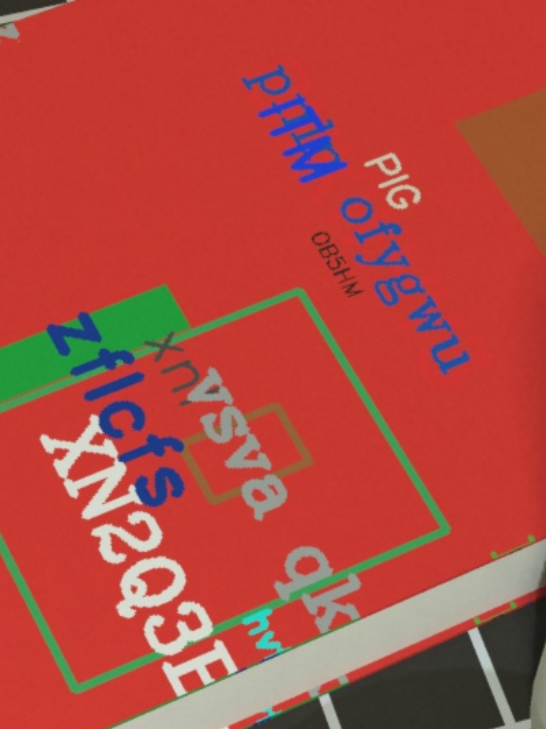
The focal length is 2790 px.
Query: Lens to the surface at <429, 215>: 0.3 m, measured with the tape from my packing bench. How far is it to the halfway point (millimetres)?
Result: That would be 150 millimetres.
